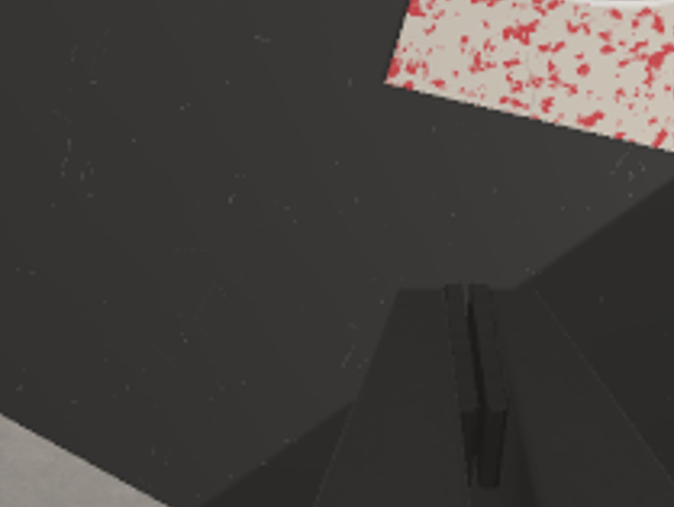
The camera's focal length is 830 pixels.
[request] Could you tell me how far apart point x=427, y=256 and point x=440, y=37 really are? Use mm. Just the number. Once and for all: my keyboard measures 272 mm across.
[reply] 117
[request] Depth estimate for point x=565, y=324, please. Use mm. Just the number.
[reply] 434
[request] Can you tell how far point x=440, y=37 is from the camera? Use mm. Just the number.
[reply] 332
